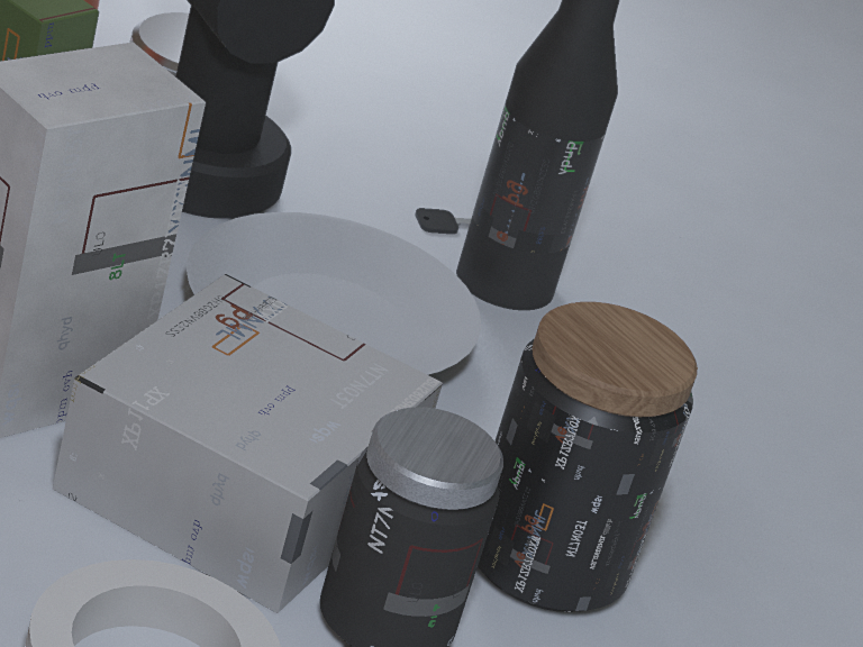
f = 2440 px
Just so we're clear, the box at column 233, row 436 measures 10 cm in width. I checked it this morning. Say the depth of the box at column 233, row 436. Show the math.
Real span ≈ 10.0 cm (your figure)
Opposite edges: (105, 357), (349, 492)
Apparent span = sqrt((349 - 105)^2 + (492 - 357)^2) = 279 px
Distance from the camera = focal length * real span / apparent span = 2440 * 10.0 / 279 = 87.5 cm
